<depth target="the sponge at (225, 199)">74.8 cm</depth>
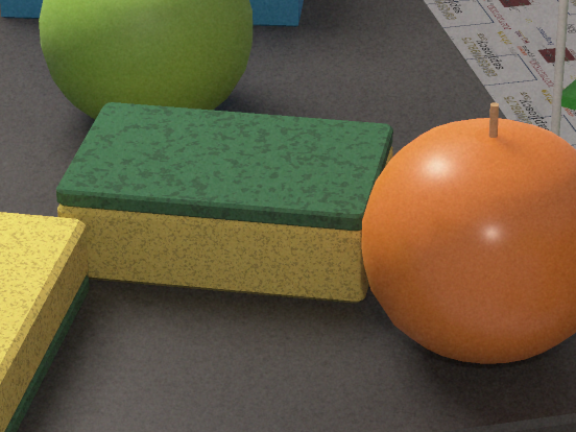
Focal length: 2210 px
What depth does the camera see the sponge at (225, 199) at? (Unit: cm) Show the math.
Distance from the camera: about 74.8 cm (from the question)
So the depth is 74.8 cm.
